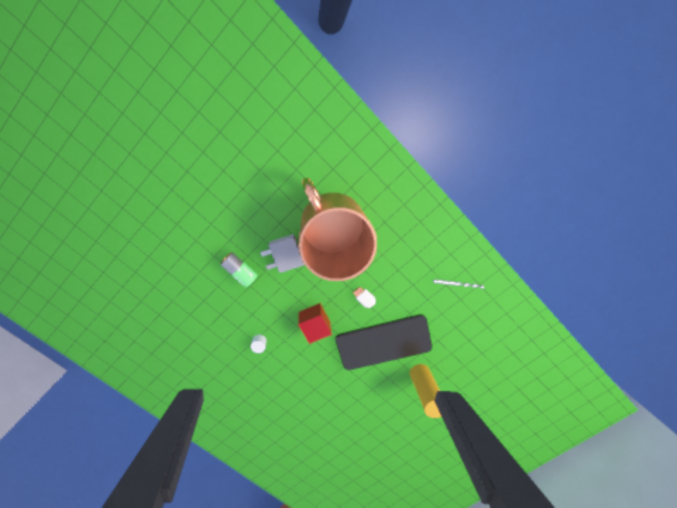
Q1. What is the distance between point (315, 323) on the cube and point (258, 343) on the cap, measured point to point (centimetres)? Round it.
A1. 10

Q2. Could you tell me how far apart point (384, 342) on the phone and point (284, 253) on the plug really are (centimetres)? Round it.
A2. 22

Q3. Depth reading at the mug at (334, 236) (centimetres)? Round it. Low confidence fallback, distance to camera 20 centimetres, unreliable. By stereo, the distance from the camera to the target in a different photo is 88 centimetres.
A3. 49

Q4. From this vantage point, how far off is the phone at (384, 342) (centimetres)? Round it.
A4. 56

